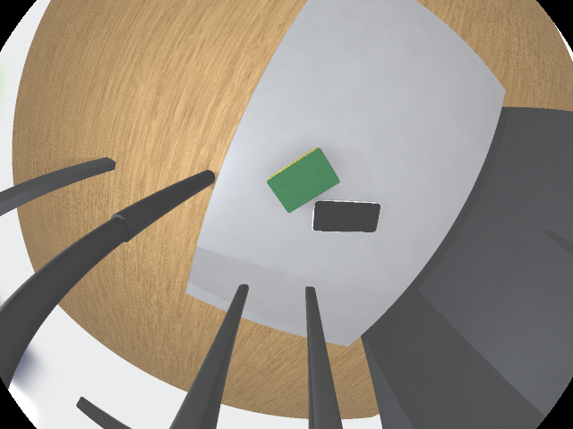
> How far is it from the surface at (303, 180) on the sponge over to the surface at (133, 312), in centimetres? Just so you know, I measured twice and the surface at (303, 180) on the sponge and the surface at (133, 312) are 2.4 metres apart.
240
